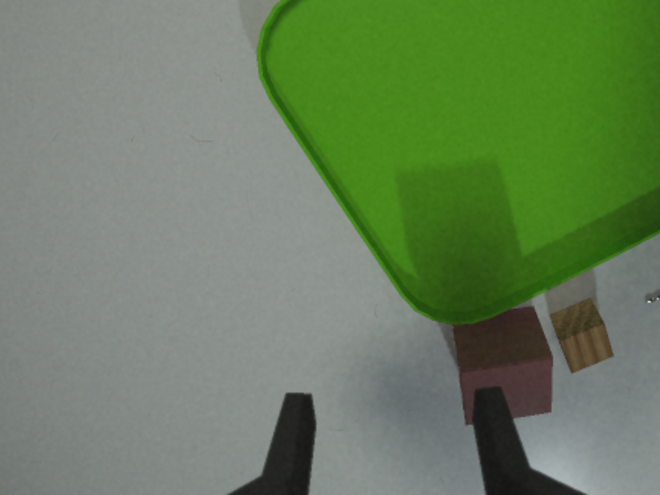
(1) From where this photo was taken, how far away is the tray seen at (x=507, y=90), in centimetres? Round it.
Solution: Measured from the camera, the tray seen at (x=507, y=90) is 32 cm away.
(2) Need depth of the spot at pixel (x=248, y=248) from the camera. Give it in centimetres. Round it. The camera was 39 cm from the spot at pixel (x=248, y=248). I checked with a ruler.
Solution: The camera is separated from the spot at pixel (x=248, y=248) by 39 cm.
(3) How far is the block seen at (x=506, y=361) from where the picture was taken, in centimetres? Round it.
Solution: The z-distance from the camera to the block seen at (x=506, y=361) is 34 cm.
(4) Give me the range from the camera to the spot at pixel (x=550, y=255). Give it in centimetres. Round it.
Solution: The distance between the lens and the spot at pixel (x=550, y=255) is 36 cm.
